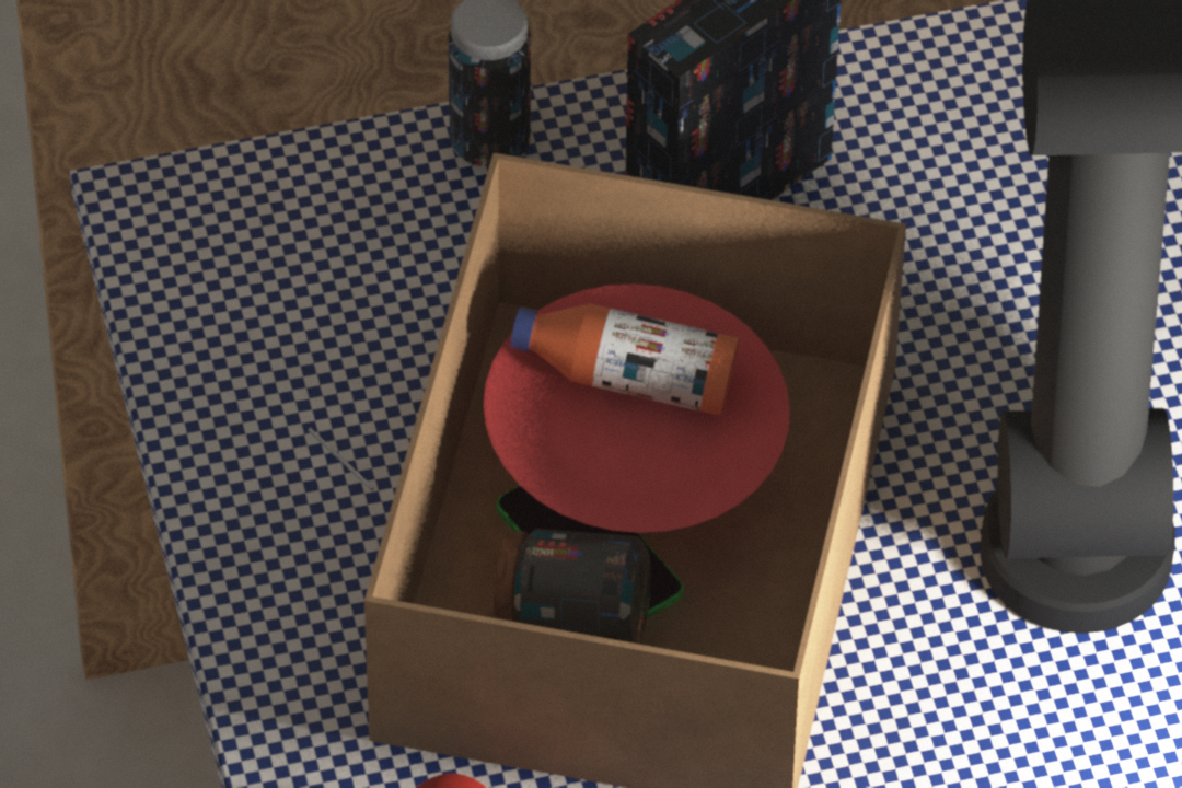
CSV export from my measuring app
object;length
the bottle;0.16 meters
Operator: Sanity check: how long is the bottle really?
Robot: 0.16 meters
